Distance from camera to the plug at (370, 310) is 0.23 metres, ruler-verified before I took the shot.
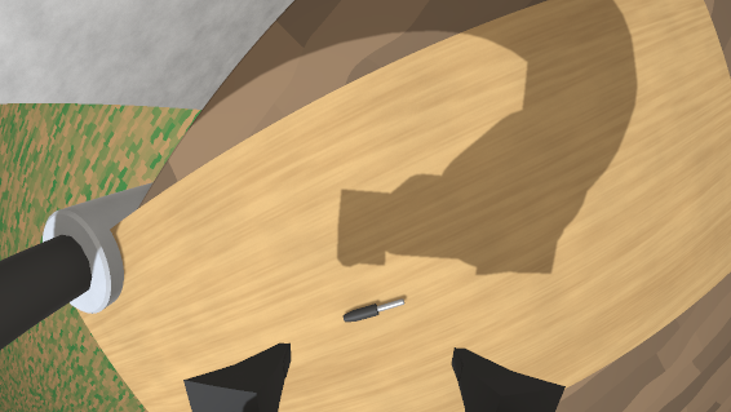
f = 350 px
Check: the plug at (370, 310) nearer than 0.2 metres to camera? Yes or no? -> No
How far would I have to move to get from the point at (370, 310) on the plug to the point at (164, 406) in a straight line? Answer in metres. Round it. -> I get 0.25 metres.
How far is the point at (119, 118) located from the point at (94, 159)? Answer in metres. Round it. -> Straight line: 0.21 metres.
